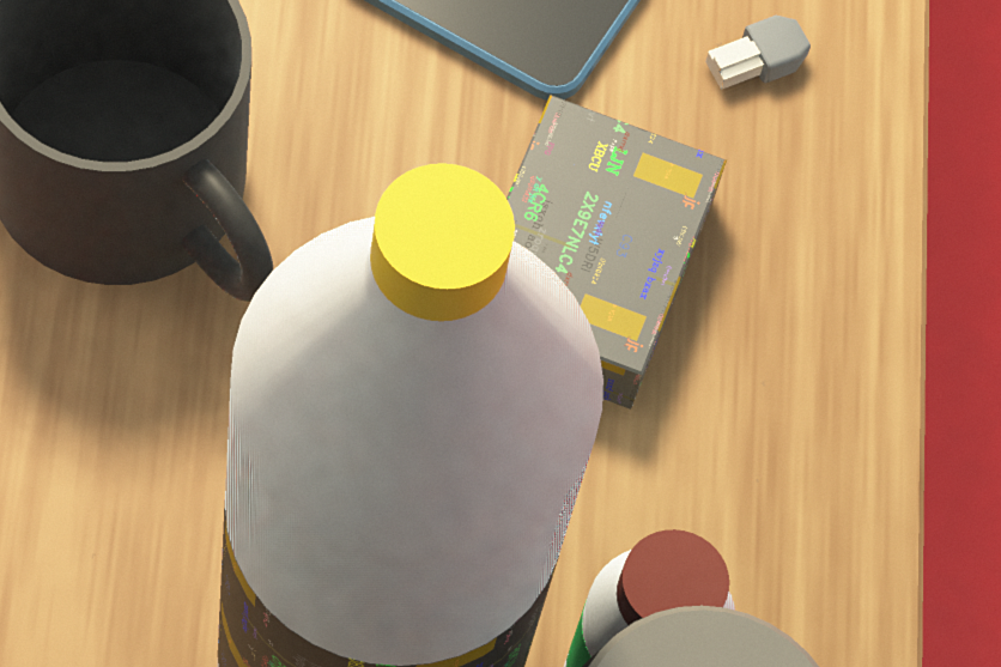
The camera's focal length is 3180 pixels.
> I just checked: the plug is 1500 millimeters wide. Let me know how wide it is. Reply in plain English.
Roughly 19 millimeters. The 1500 millimeters figure must have the wrong number or unit.
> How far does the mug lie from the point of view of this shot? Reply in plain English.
Its depth is about 1033 millimeters.
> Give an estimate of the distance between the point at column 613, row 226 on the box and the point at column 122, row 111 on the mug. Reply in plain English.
My estimate is 165 millimeters.
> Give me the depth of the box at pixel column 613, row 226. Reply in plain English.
That's 1000 millimeters.
